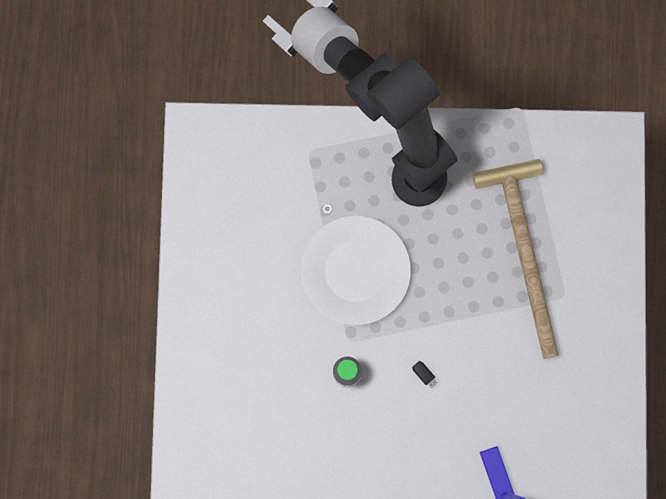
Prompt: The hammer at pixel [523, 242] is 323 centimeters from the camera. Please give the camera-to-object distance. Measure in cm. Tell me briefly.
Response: 323 centimeters.

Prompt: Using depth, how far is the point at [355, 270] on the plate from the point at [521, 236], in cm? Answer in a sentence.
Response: It comes to 38 centimeters.

